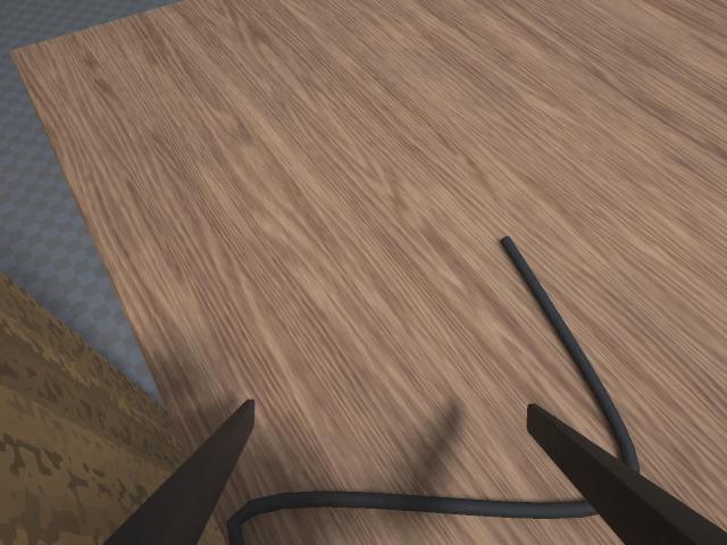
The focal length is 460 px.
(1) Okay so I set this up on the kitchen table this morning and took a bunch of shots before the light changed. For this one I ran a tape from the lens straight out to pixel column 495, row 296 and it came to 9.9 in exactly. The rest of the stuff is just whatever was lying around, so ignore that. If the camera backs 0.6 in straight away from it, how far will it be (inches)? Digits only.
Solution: 10.5
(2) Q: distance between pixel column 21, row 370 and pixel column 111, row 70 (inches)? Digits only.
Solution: 11.3
